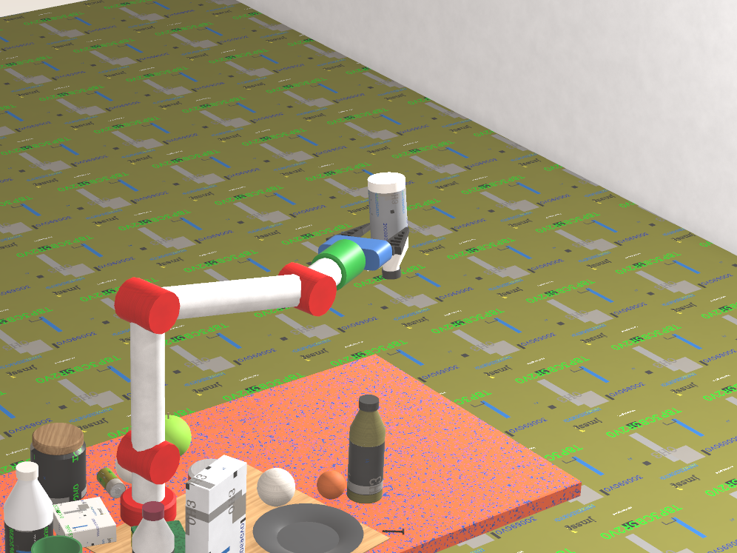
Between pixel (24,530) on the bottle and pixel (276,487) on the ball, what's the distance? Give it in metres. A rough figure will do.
Looks like 0.4 m.
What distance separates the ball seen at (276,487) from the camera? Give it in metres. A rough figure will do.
Looks like 3.3 m.
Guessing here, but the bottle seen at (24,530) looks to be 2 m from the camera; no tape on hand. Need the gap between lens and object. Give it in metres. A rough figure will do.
Maybe 3.1 m.
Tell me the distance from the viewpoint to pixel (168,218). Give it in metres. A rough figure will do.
Looks like 6.6 m.
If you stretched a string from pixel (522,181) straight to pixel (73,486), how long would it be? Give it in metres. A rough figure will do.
About 3.7 m, straight-line.
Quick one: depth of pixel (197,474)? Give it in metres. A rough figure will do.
Its depth is about 3.2 m.
